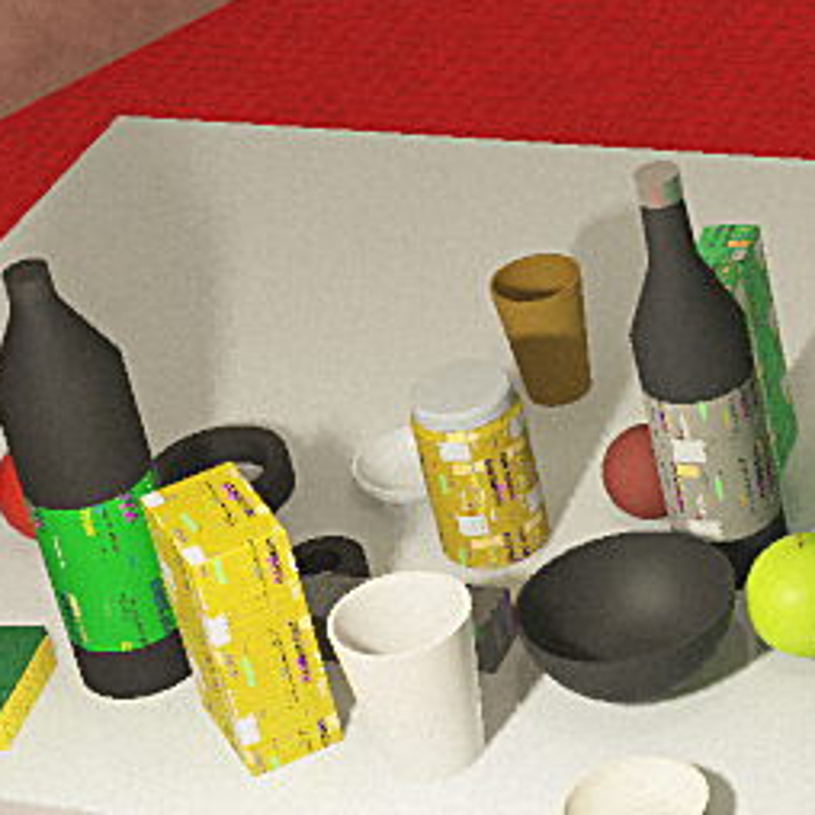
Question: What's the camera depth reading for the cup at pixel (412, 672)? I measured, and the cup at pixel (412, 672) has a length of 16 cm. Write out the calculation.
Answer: Physical size = 16.0 cm (given)
Edge pixels: (395, 576), (415, 780)
Size in pixels = √((415 - 395)² + (780 - 576)²) = 205 px
Focal length ≈ 4270 px
Depth = focal length × physical size / size in pixels = 4270 × 16.0 / 205 = 333.3 cm
